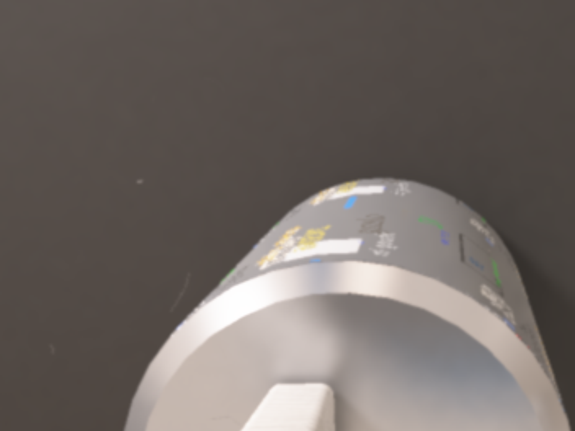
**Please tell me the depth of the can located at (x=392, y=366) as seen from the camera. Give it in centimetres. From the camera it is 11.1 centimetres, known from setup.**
11.1 centimetres

